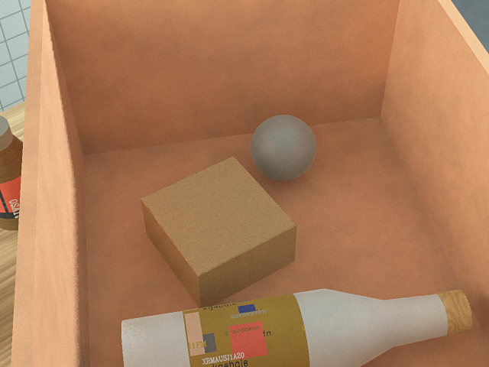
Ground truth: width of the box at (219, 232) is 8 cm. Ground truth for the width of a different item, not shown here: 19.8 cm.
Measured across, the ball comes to 4.5 cm.
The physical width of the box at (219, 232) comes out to 8 cm.
